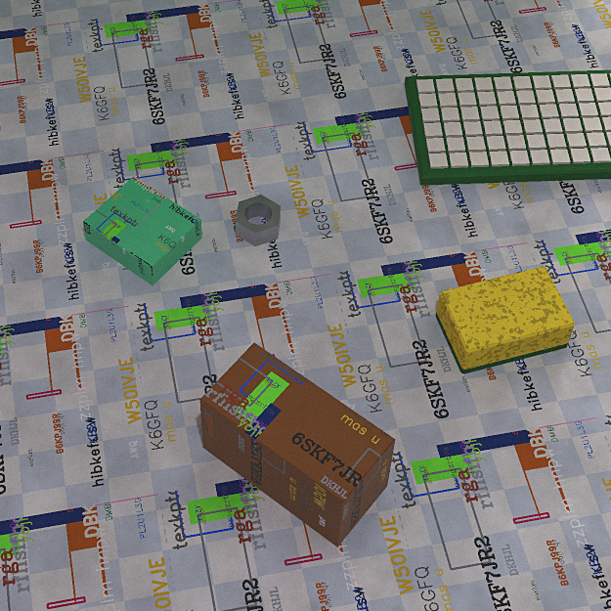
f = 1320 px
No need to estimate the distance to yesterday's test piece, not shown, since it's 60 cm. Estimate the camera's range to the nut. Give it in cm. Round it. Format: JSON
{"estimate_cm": 121}
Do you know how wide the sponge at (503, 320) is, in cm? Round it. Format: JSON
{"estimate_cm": 7}
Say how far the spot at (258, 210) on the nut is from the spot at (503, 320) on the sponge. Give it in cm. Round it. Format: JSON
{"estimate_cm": 25}
